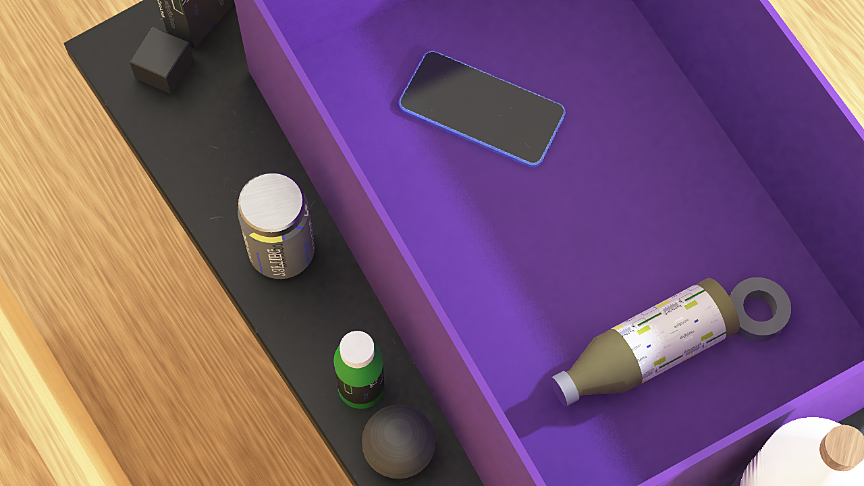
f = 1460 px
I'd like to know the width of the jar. About 6 cm
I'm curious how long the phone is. About 16 cm
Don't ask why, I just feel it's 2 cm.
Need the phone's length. About 16 cm
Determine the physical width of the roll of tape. About 5 cm
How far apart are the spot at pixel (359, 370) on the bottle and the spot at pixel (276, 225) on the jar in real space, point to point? About 15 cm
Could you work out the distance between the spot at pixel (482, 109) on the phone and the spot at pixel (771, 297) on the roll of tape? About 34 cm
